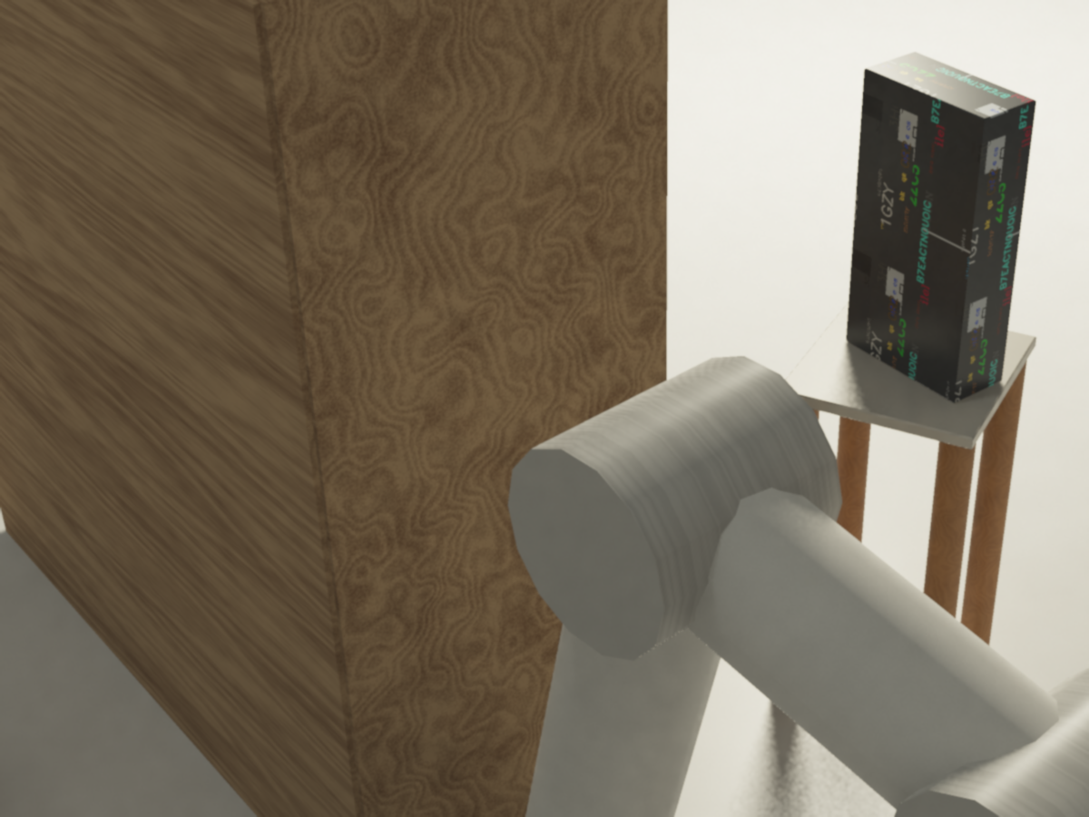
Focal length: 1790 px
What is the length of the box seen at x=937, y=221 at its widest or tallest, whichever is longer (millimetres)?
181 mm
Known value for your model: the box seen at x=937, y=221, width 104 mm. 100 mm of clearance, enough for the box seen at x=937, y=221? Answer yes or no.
no
